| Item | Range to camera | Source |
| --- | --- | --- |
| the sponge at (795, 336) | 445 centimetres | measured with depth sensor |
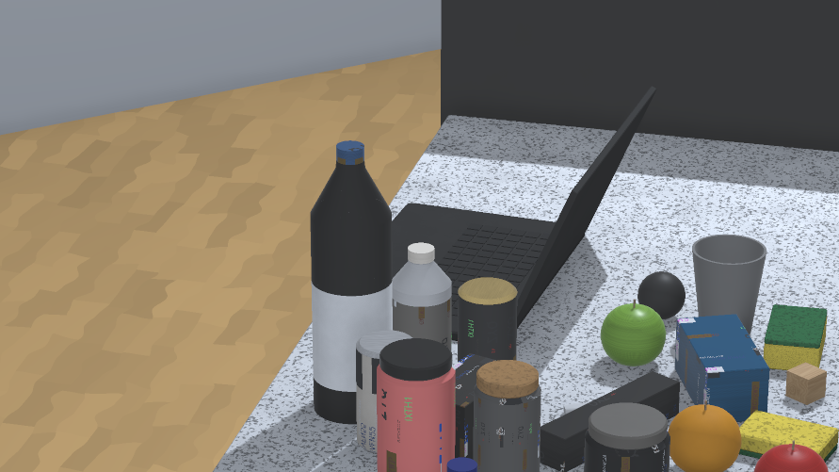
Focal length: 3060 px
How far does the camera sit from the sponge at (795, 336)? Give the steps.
Distance = 445.0 cm (your figure)
So the depth is 445.0 cm.
